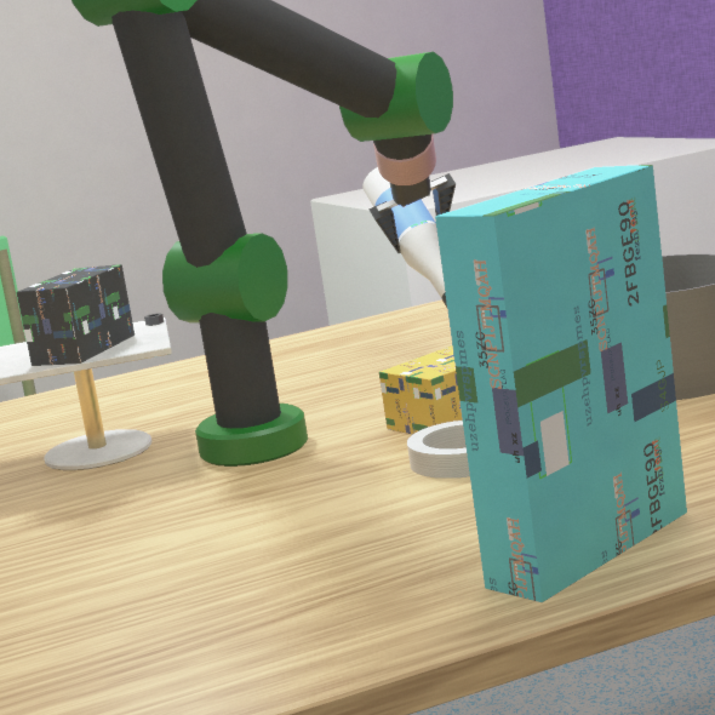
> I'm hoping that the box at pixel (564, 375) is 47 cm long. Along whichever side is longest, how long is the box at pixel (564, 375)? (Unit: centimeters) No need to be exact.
Along its longest axis, the box at pixel (564, 375) measures 29 cm.
